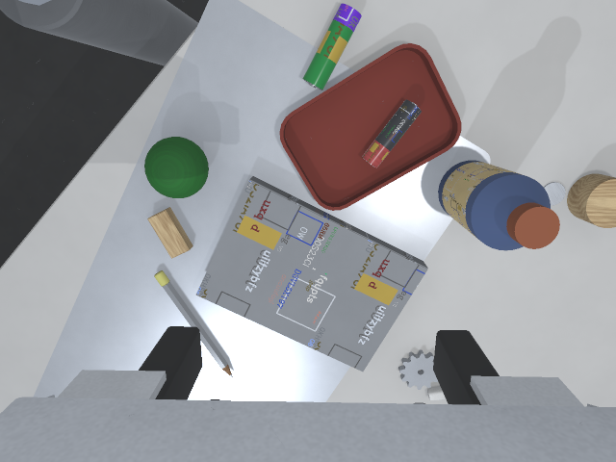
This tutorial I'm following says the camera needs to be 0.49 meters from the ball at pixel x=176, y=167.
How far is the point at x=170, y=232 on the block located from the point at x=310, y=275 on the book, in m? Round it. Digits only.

0.15

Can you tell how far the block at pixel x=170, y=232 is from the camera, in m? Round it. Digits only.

0.42

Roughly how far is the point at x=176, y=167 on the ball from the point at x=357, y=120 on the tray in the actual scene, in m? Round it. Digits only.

0.17

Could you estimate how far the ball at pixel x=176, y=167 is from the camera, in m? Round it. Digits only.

0.36

